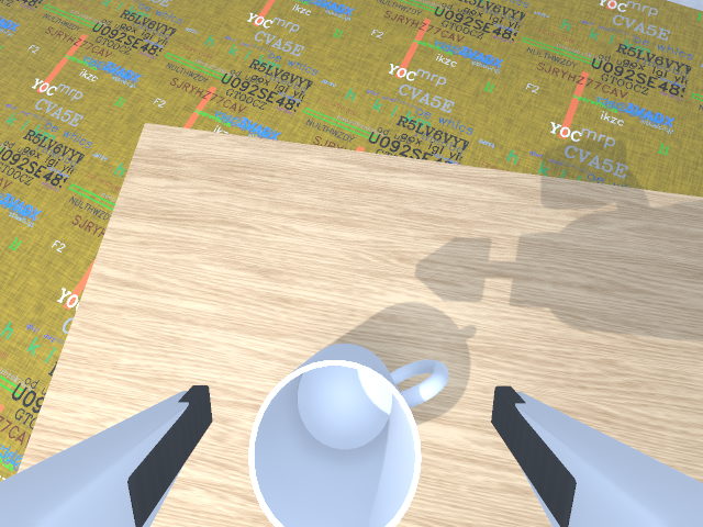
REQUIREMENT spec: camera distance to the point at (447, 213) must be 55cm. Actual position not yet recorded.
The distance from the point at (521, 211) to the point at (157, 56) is 45.9cm.
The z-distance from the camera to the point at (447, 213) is 27.7cm.
